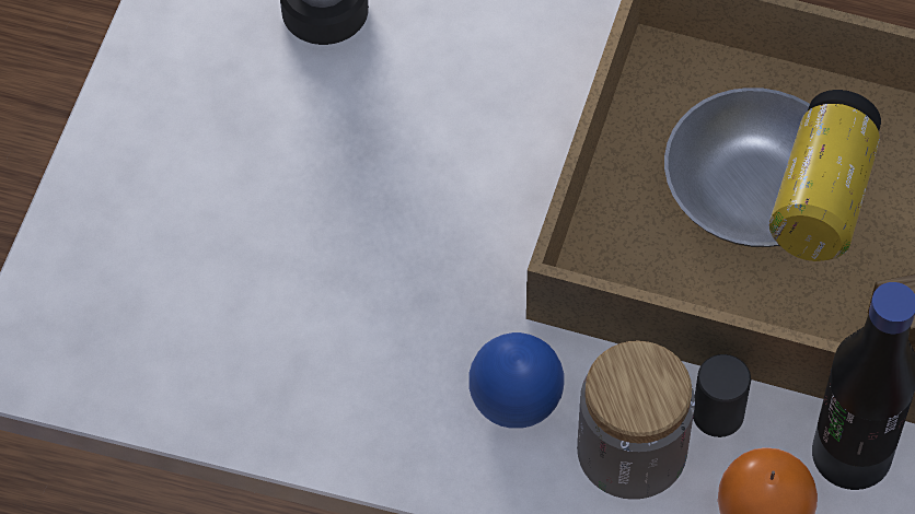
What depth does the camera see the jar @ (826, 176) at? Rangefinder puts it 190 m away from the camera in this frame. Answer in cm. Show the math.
190 m can't be right, so I'll go by the picture.
Real span ≈ 13.9 cm
Edge pixels: (802, 259), (850, 91)
Span in the image = √((850 - 802)² + (259 - 91)²) = 175 px
Focal length ≈ 2420 px
Depth = focal length · real span / span in the image = 2420 · 13.9 / 175 = 192.2 cm
